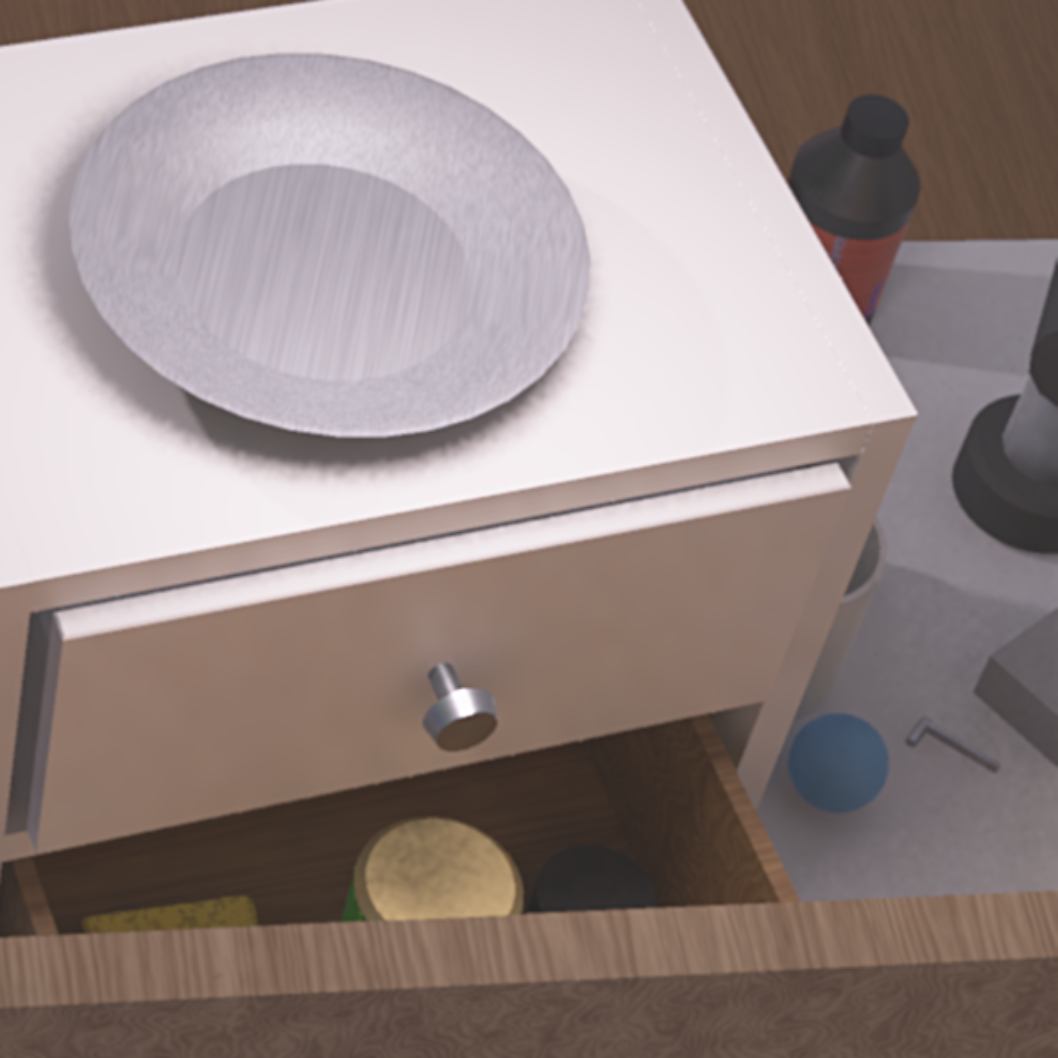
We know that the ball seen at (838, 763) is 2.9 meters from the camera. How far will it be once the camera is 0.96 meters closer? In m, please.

1.94 meters

